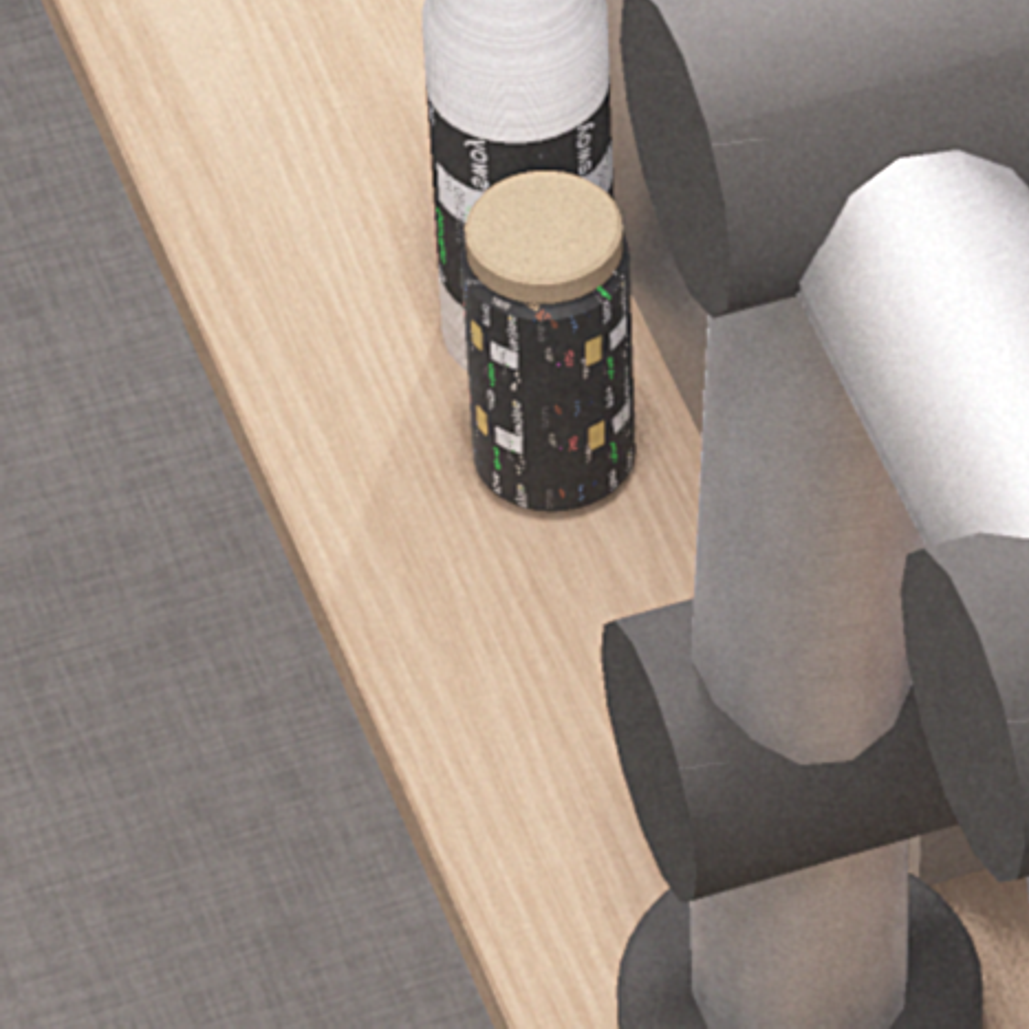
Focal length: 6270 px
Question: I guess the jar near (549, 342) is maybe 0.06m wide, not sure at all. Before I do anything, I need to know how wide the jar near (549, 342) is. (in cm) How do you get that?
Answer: Distance from the camera ≈ 256.8 cm
Edge pixels: (466, 345), (631, 337)
Apparent size = √((631 - 466)² + (345 - 337)²) = 165 px
Actual size = distance from the camera × apparent size / focal length = 256.8 × 165 / 6270 = 6.8 cm
